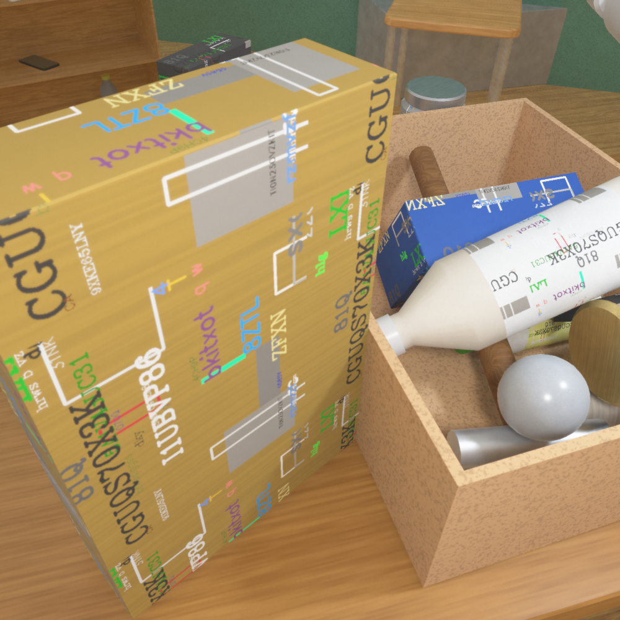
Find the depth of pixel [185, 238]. About 0.226 m
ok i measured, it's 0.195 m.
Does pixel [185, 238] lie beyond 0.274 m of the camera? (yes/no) No
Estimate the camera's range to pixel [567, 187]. About 0.443 m
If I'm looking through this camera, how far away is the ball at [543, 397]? About 0.311 m
